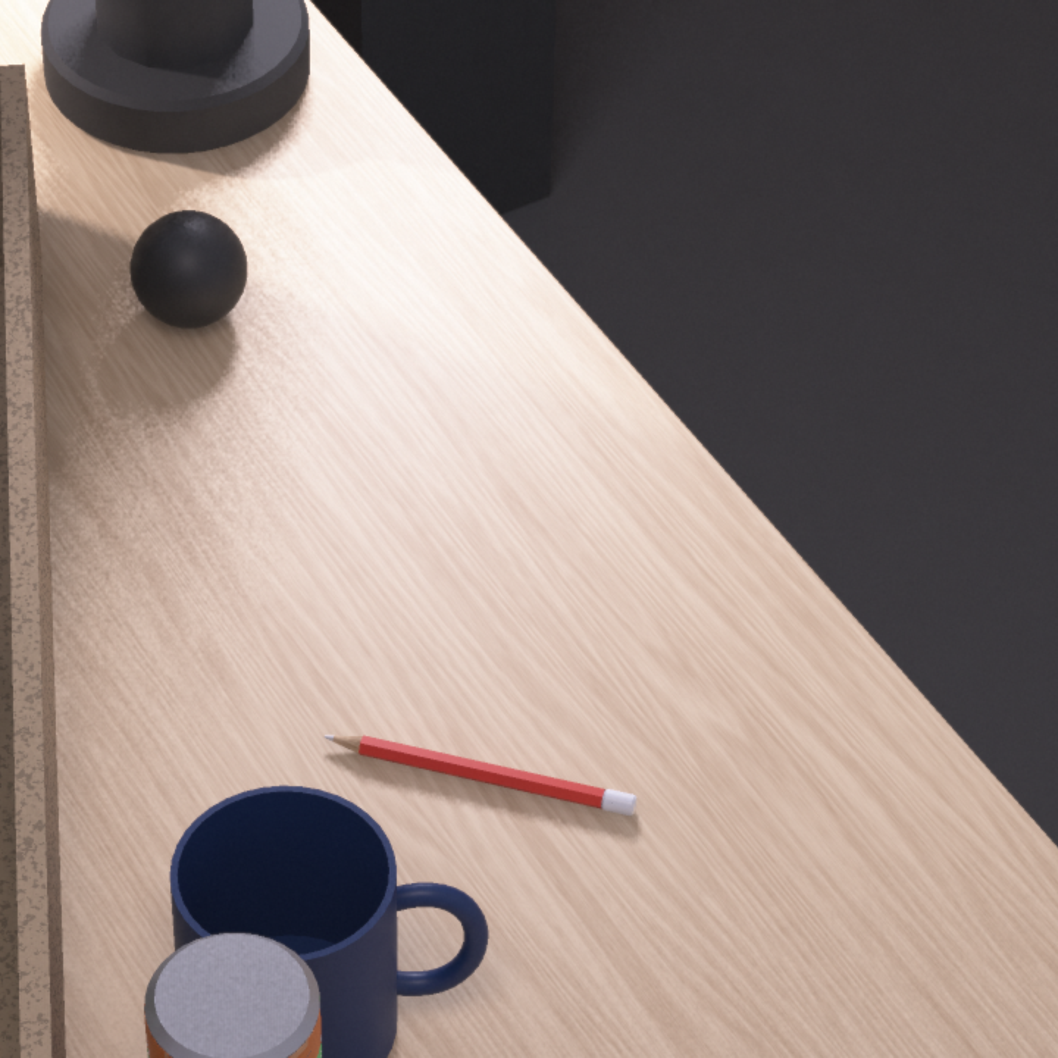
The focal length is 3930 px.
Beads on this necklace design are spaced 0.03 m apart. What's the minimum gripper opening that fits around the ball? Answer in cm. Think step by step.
Depth ≈ 187.5 cm
Edges: (137, 294), (240, 243)
Size in pixels = √((240 - 137)² + (294 - 243)²) = 115 px
Actual size = depth · size in pixels / focal length = 187.5 · 115 / 3930 = 5.5 cm
